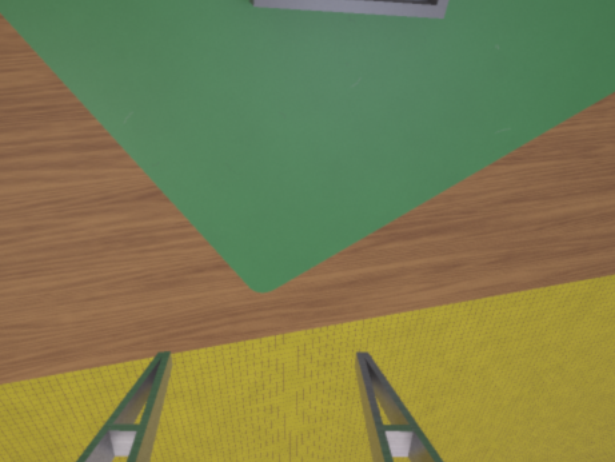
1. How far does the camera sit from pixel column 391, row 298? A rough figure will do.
About 0.39 metres.
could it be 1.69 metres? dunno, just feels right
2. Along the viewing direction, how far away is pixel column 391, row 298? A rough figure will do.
About 0.39 metres.
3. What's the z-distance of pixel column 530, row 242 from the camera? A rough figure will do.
About 0.4 metres.
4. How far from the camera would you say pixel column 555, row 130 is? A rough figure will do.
About 0.34 metres.
